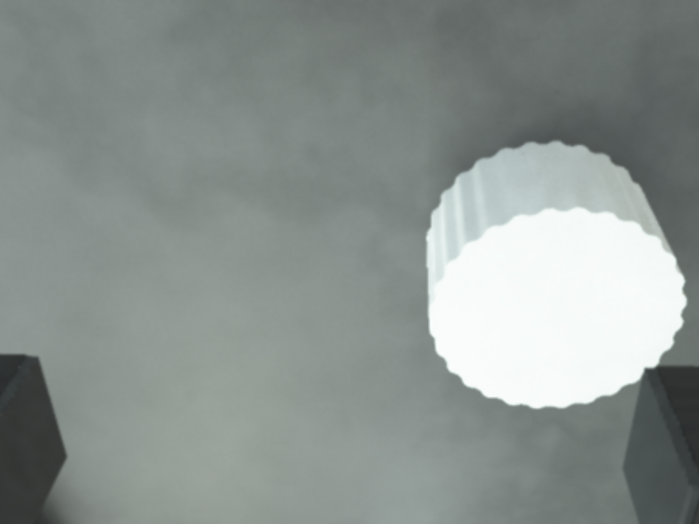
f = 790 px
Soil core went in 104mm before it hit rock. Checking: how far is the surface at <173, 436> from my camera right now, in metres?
roughly 0.261 meters

